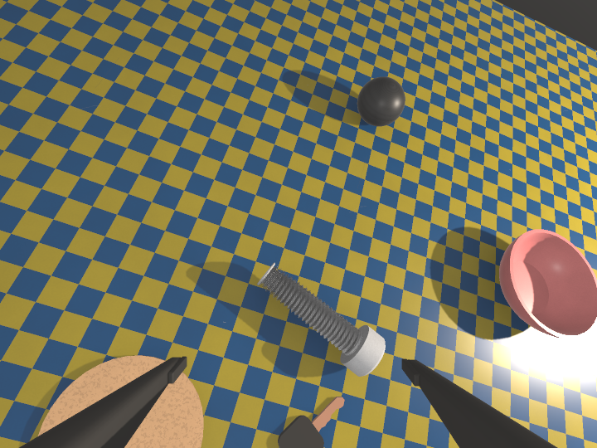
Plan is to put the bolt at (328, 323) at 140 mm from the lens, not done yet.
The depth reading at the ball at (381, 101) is 284 mm.
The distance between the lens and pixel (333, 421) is 223 mm.
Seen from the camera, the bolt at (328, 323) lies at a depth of 222 mm.
